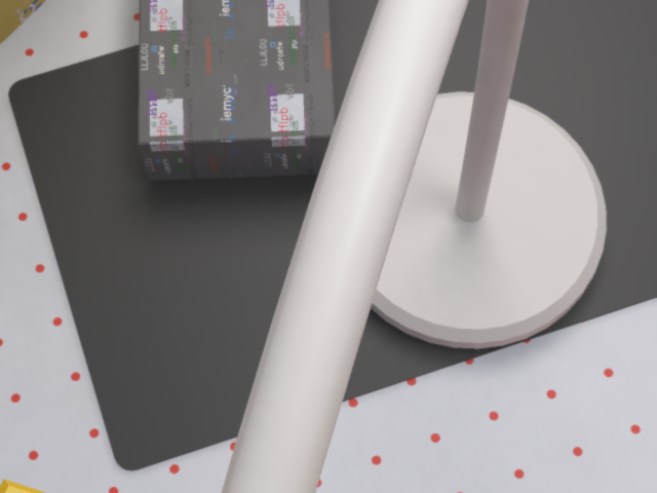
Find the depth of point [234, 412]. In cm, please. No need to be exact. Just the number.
69
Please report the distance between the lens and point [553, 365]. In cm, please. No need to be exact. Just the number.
70
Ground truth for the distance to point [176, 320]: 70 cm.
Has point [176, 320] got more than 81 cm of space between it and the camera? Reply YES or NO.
NO
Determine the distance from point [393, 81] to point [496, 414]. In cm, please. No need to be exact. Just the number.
47
